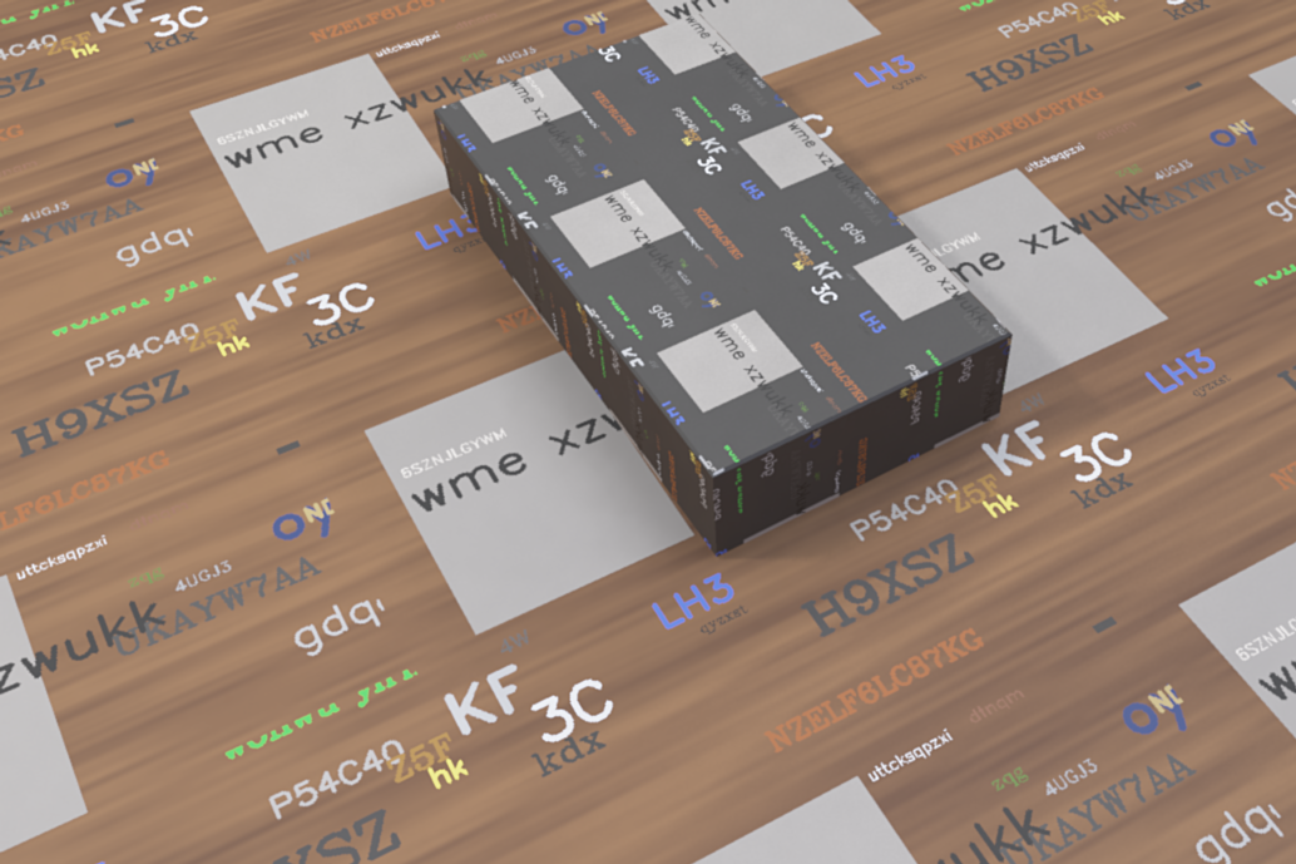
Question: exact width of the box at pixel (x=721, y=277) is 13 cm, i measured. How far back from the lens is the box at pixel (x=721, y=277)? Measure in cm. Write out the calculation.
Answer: True size = 13.0 cm (as stated)
Edges: (577, 365), (848, 166)
Size in the image = √((848 − 577)² + (365 − 166)²) = 336 px
Focal length ≈ 1620 px
Depth = focal length × true size ÷ size in the image = 1620 × 13.0 ÷ 336 = 62.7 cm
